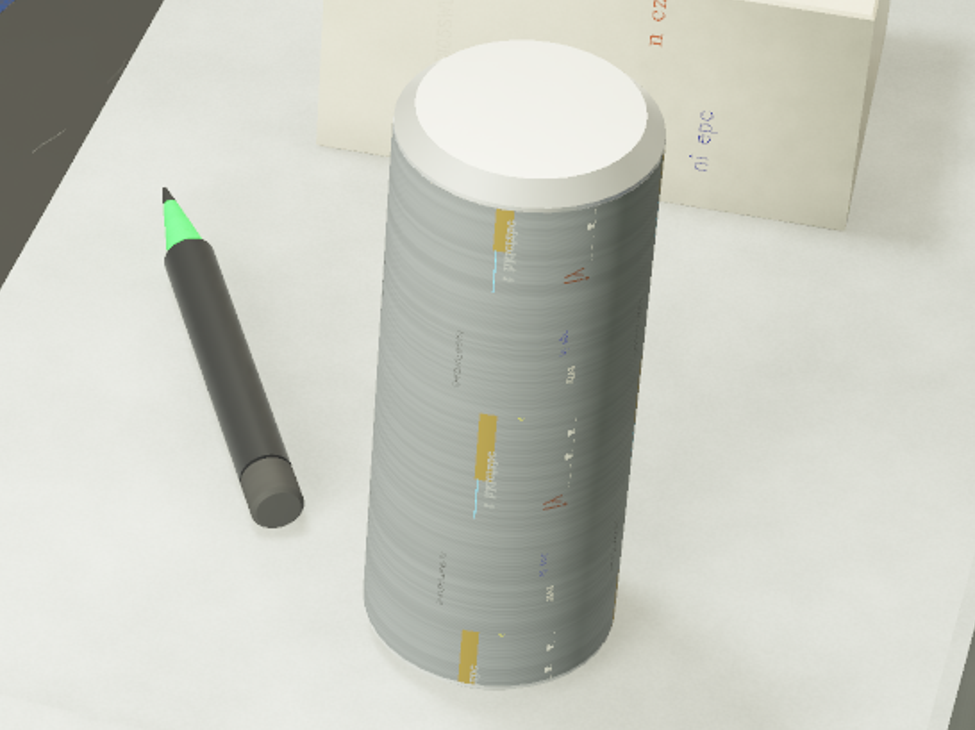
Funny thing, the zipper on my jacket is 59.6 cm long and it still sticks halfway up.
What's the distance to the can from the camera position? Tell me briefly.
The depth is 88.5 cm.
